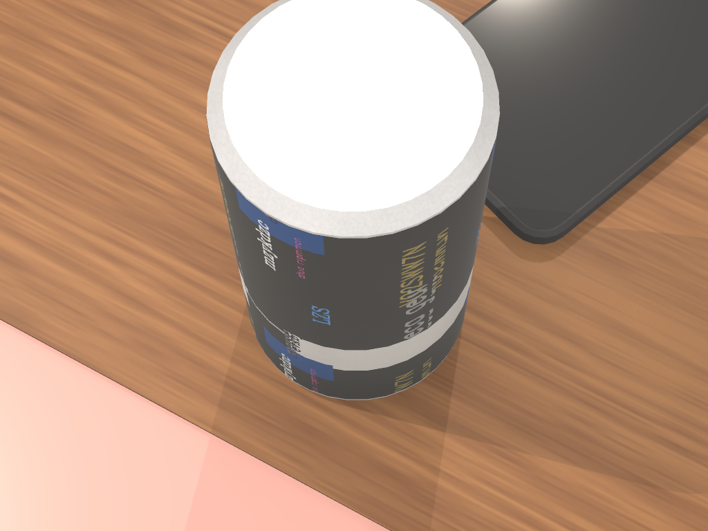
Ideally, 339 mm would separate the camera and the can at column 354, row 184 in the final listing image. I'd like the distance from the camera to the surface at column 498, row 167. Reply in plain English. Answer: Maybe 414 mm.
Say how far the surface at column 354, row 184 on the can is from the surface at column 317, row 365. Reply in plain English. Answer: approx 93 mm
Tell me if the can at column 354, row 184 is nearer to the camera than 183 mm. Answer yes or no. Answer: no
